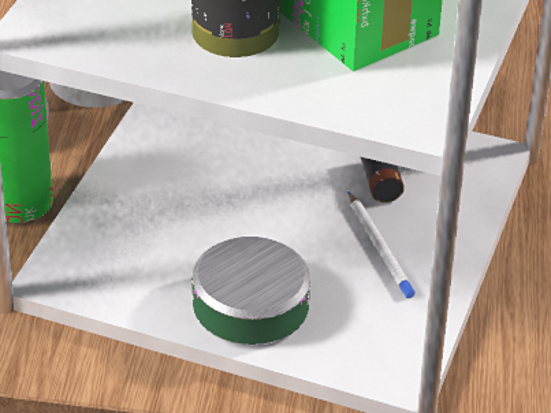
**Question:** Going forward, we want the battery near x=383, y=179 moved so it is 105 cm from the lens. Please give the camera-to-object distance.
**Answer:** 139 cm

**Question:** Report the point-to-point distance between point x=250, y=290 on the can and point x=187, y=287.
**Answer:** 7 cm

